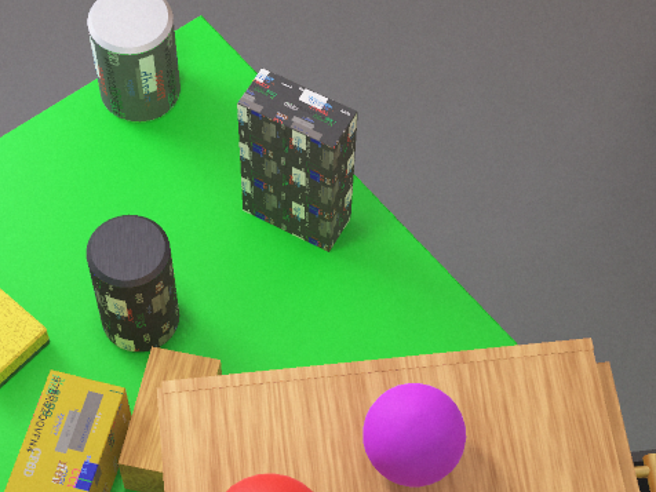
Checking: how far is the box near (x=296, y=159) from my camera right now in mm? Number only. 1243
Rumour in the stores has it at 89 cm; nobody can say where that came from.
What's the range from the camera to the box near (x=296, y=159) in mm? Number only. 1243
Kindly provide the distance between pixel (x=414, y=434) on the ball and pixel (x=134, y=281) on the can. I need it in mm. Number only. 368
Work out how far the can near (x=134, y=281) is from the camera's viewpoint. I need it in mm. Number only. 1188
